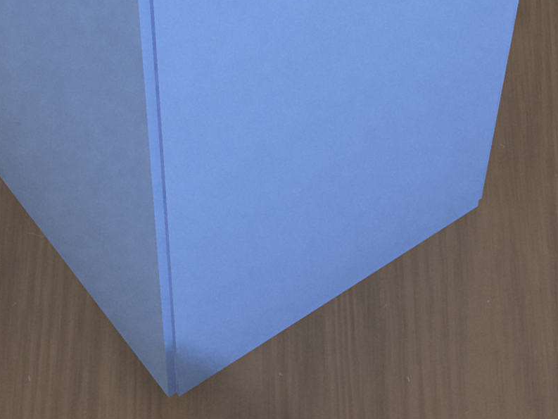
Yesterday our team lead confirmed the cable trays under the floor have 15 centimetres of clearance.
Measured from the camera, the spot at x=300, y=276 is 131.5 centimetres away.
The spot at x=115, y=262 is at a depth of 126.9 centimetres.
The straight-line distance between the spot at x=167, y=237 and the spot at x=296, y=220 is 11.5 centimetres.
